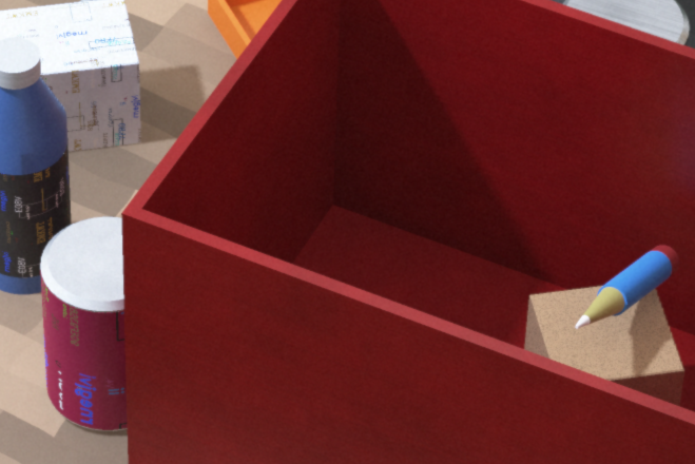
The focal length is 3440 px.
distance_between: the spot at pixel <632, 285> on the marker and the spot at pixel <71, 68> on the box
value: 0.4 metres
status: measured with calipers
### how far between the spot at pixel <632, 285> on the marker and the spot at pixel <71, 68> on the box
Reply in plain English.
Straight line: 0.4 metres.

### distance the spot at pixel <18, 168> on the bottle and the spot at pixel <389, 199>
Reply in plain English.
It comes to 0.24 metres.

